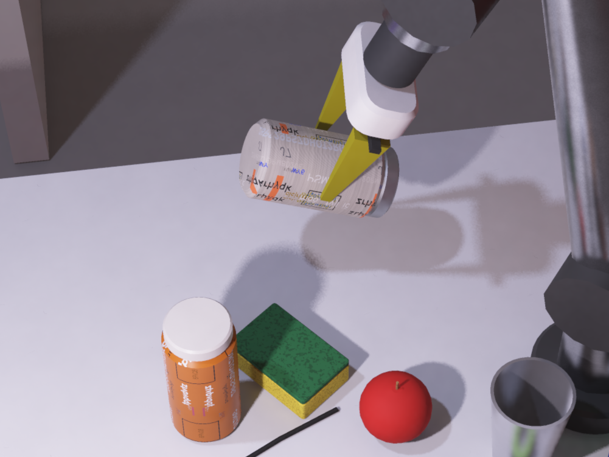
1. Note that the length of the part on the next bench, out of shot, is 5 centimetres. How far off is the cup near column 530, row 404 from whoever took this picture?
~148 centimetres.
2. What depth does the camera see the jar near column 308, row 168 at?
~151 centimetres.
